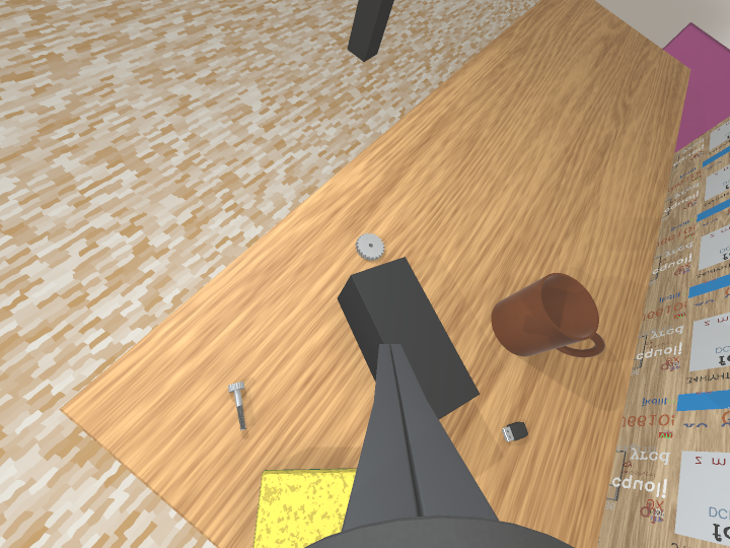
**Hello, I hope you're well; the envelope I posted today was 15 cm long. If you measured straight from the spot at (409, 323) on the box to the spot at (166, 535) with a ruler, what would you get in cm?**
112.1

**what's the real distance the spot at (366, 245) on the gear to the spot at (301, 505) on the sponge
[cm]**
28

